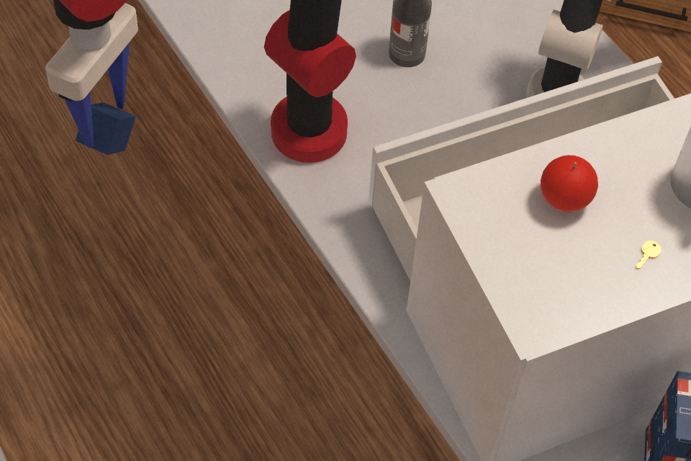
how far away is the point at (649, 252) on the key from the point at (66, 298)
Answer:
150 cm.
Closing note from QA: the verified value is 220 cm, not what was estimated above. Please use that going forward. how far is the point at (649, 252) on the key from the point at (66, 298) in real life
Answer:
220 cm.
